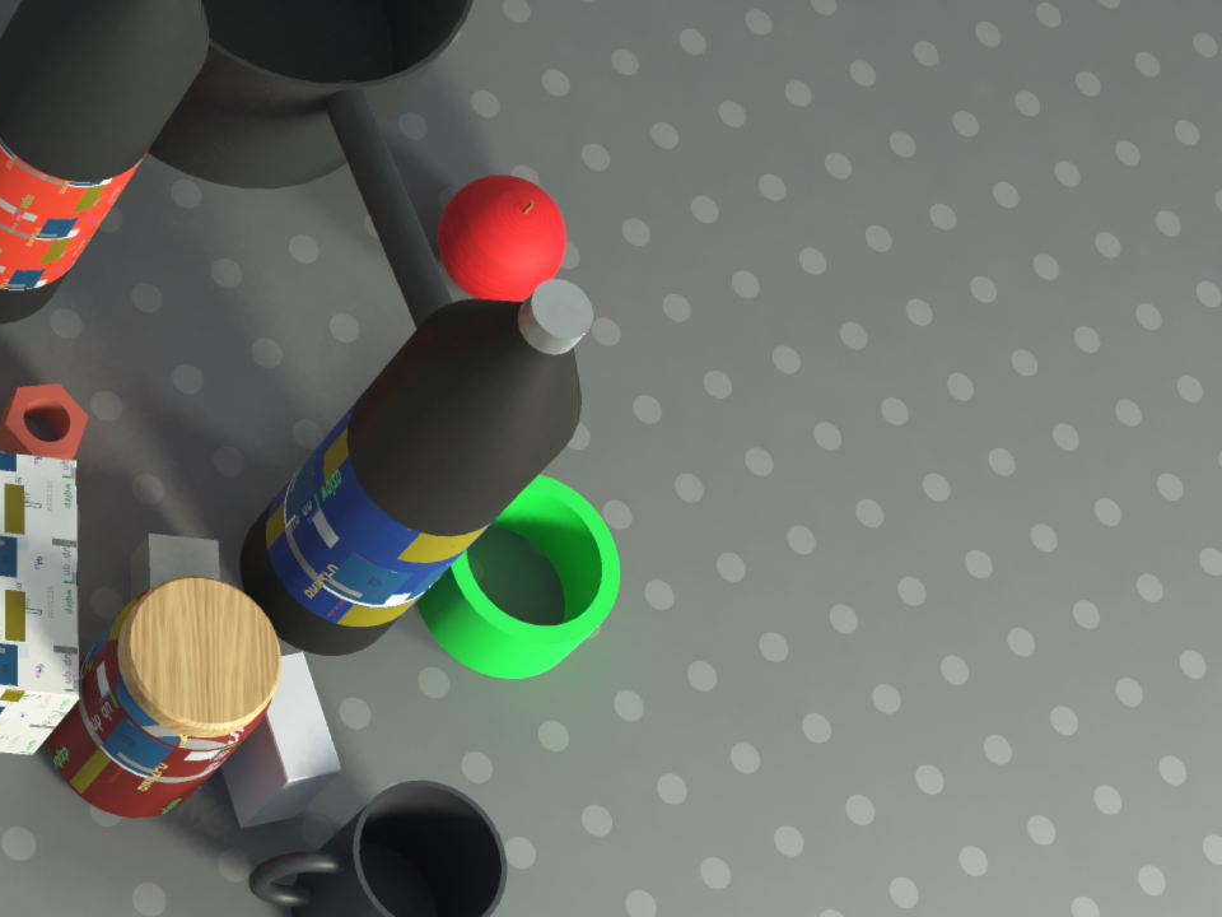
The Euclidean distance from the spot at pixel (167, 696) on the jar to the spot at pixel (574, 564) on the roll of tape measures 31 cm.
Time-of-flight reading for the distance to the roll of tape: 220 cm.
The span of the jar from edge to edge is 9 cm.
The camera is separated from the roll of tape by 220 cm.
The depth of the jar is 195 cm.
